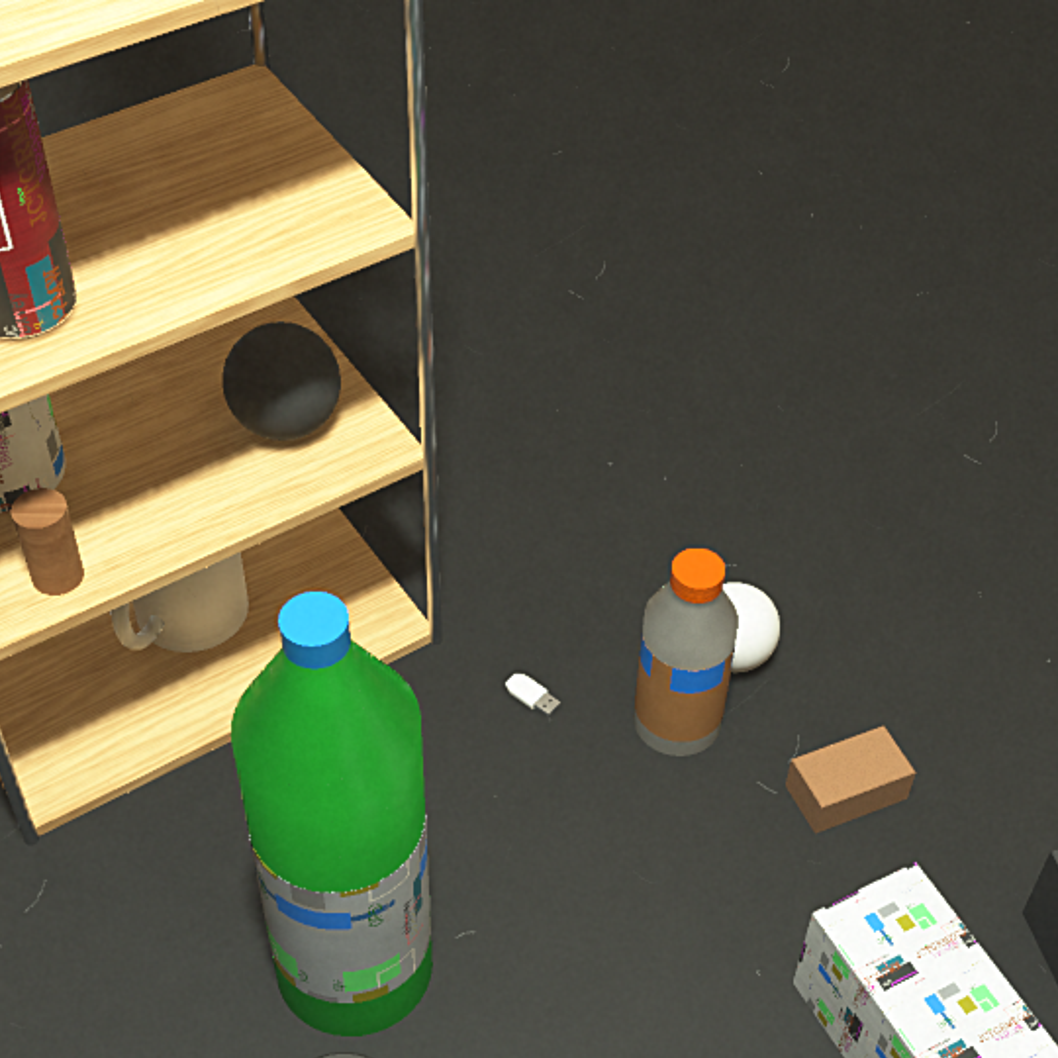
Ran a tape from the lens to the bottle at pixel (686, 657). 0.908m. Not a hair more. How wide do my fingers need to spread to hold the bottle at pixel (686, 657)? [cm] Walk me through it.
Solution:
Depth ≈ 90.8 cm, as given
Opposite edges: (642, 645), (731, 658)
Span in pixels = sqrt((731 - 642)^2 + (658 - 645)^2) = 90 px
Focal length ≈ 1790 px
True span = depth * span in pixels / focal length = 90.8 * 90 / 1790 = 4.6 cm
